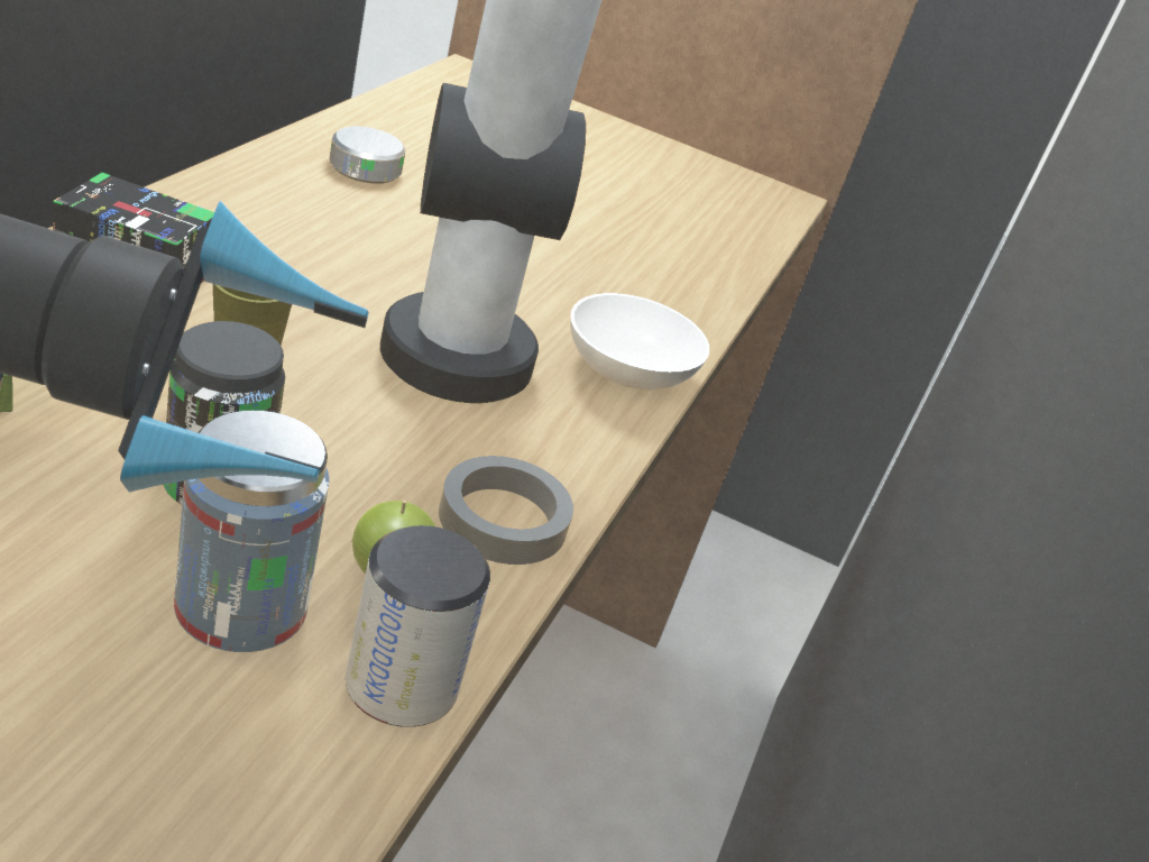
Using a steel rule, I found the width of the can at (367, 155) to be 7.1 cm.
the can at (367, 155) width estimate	7.1 cm
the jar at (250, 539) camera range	61.8 cm
